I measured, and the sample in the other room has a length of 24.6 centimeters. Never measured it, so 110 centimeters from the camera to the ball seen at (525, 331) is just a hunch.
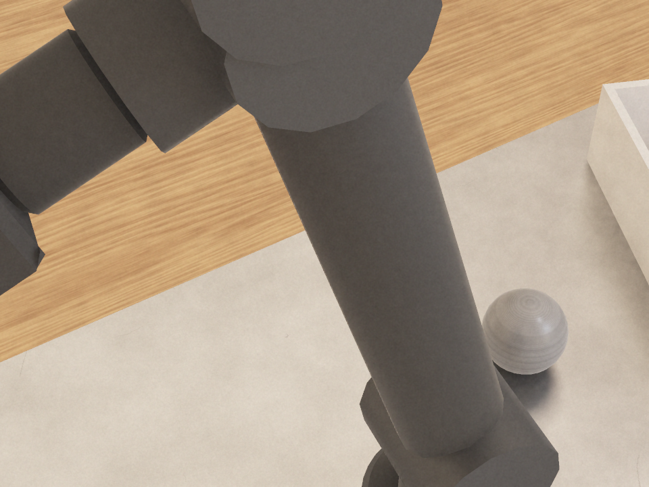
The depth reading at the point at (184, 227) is 224.7 centimeters.
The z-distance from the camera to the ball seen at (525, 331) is 80.5 centimeters.
